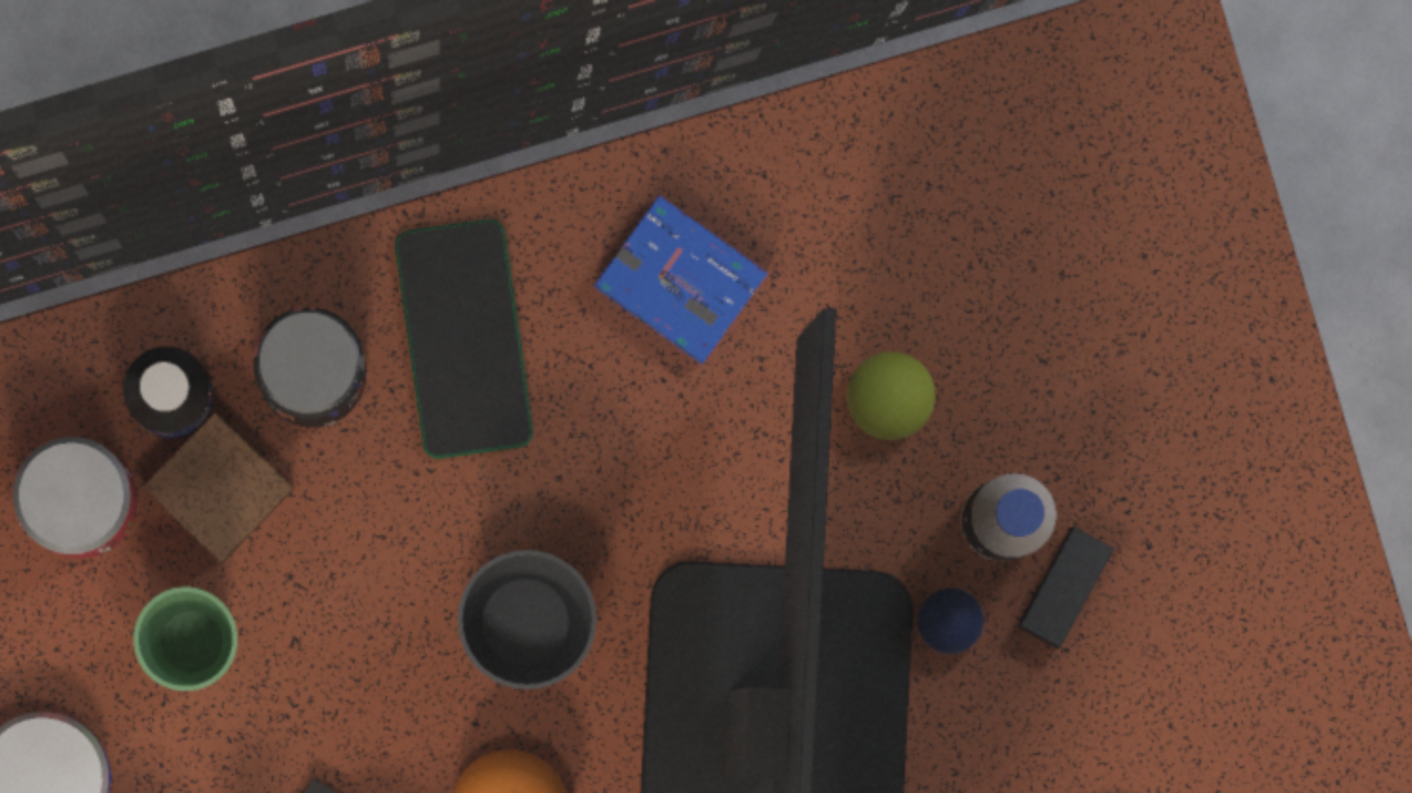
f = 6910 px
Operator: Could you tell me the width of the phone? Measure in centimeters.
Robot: 7 centimeters
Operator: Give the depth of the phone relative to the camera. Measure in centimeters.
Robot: 446 centimeters
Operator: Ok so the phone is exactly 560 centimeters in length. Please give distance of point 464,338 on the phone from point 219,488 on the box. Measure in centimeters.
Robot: 19 centimeters
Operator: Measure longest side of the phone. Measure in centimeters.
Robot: Roughly 15 centimeters. The 560 centimeters figure must have the wrong number or unit.
